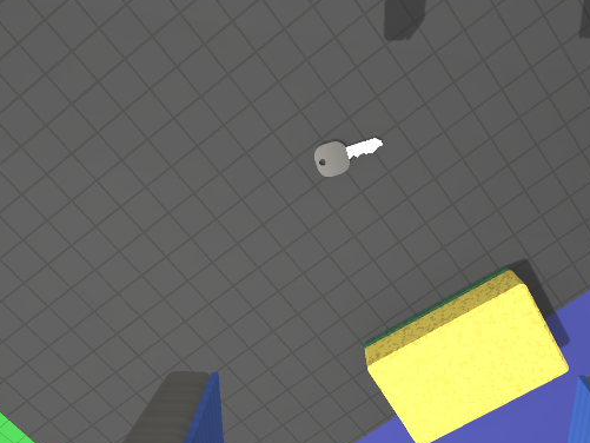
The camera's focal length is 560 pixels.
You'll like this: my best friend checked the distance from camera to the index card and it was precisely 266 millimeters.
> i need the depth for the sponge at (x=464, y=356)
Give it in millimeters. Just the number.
334
